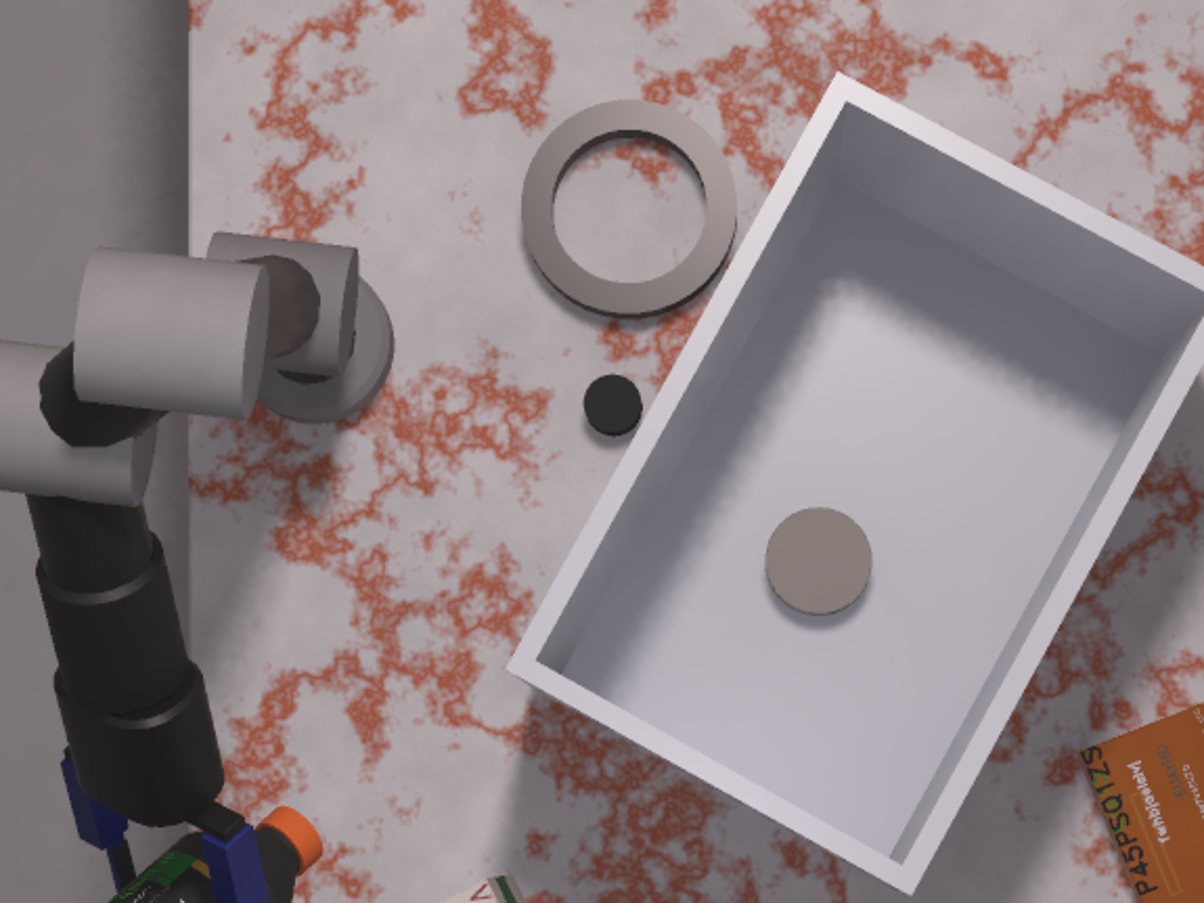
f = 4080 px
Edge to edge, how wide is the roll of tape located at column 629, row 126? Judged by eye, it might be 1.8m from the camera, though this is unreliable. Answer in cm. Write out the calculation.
Depth ≈ 199.3 cm
Edge pixels: (522, 209), (736, 209)
Size in the image = 736 - 522 = 214 px
Physical size = depth · size in the image / focal length = 199.3 · 214 / 4080 = 10.5 cm
